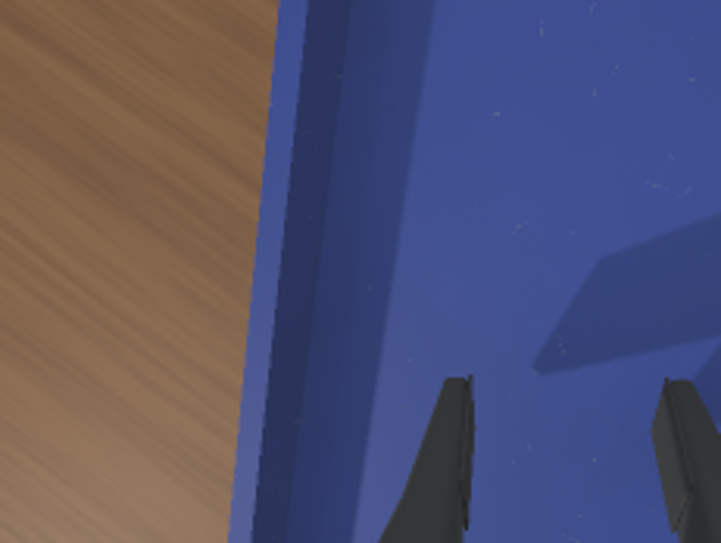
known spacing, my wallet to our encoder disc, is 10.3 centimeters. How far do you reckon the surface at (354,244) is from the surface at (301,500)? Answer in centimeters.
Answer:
6.4 centimeters.
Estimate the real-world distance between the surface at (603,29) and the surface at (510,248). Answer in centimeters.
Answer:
4.3 centimeters.
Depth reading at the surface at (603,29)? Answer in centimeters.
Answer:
9.8 centimeters.
